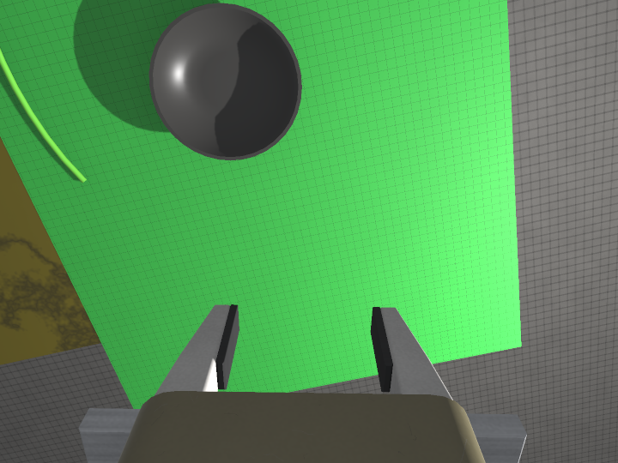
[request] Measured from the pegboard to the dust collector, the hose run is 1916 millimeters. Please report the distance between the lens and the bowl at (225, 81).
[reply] Approx. 406 millimeters
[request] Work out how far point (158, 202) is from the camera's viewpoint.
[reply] Approx. 452 millimeters
